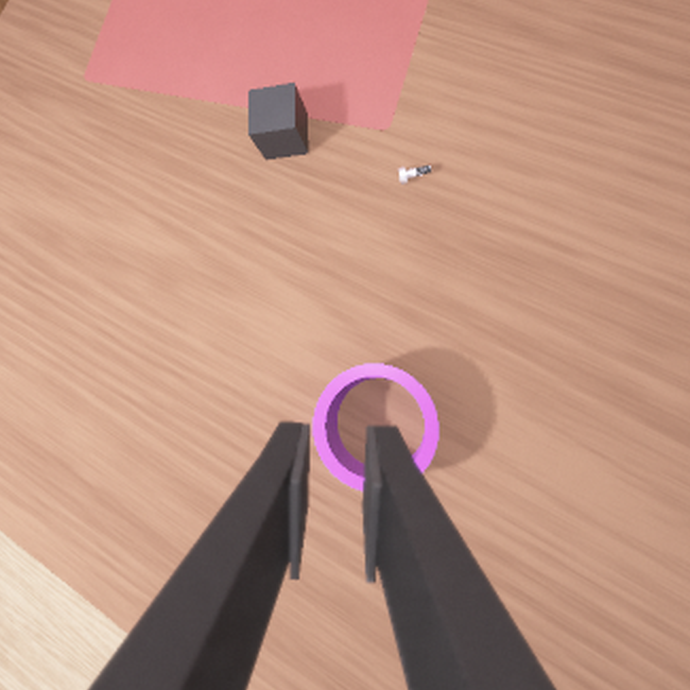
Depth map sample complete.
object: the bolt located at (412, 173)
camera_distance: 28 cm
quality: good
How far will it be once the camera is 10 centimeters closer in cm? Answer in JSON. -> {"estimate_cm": 18}
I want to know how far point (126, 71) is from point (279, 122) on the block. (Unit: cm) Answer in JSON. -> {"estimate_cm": 16.8}
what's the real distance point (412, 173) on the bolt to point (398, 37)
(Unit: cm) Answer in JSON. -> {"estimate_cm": 10.9}
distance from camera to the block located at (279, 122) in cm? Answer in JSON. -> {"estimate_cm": 27.4}
